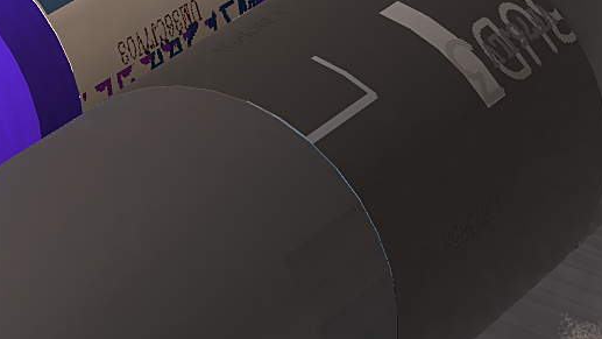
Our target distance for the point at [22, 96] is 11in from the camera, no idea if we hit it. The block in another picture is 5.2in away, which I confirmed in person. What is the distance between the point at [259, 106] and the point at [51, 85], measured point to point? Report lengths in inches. 1.9in.
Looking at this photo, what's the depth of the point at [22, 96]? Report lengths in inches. 20.3in.
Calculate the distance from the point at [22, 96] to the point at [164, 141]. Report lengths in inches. 2.1in.
